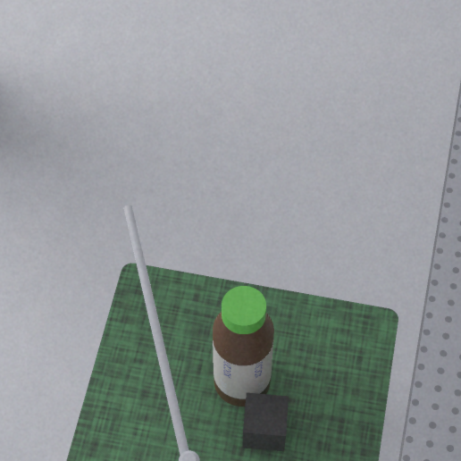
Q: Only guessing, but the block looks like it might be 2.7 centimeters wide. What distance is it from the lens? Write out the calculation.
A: True size ≈ 3.1 cm
Endpoints: (243, 420), (286, 423)
Apparent size = √((286 − 243)² + (423 − 420)²) = 43 px
Focal length ≈ 1160 px
Distance = focal length × true size ÷ apparent size = 1160 × 3.1 ÷ 43 = 83.6 cm
